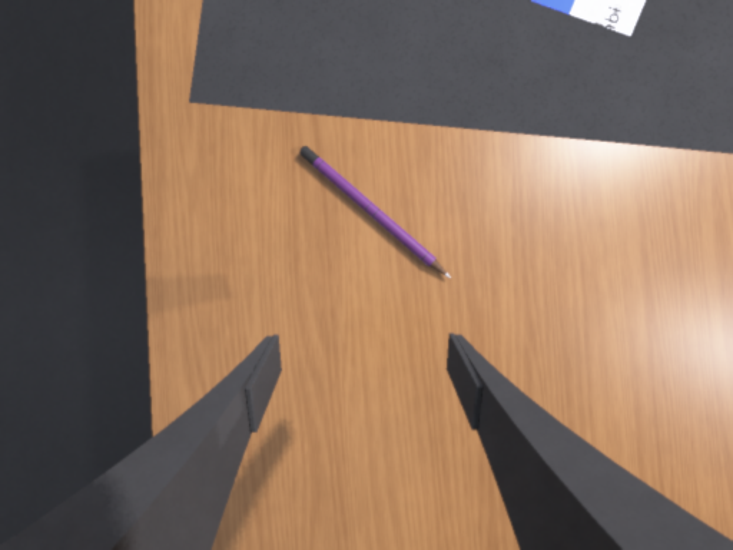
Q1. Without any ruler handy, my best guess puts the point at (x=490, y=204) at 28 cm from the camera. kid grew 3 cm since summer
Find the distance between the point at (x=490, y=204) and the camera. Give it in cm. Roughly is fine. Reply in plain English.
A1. Seen from the camera, the point at (x=490, y=204) lies at a depth of 25 cm.

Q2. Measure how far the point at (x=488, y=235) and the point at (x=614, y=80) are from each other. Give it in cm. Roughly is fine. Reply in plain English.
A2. A straight line from the point at (x=488, y=235) to the point at (x=614, y=80) would be 14 cm long.

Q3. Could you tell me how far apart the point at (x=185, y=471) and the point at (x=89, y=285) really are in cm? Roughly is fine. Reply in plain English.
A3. The vector from the point at (x=185, y=471) to the point at (x=89, y=285) has a length of 113 cm.

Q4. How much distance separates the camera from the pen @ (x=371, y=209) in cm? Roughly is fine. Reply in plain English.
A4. The scene depth at the pen @ (x=371, y=209) is 24 cm.

